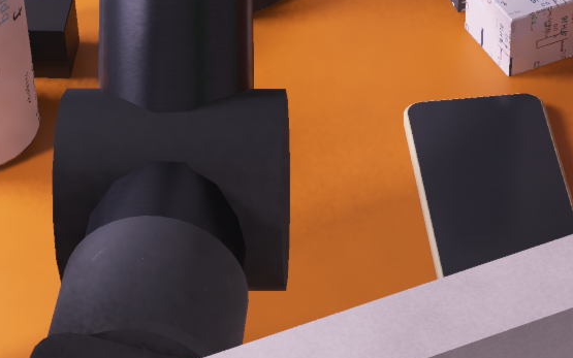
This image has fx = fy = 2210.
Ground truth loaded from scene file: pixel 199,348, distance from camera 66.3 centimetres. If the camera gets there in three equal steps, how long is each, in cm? 22.1 centimetres
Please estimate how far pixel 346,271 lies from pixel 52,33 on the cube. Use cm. 17.4 centimetres
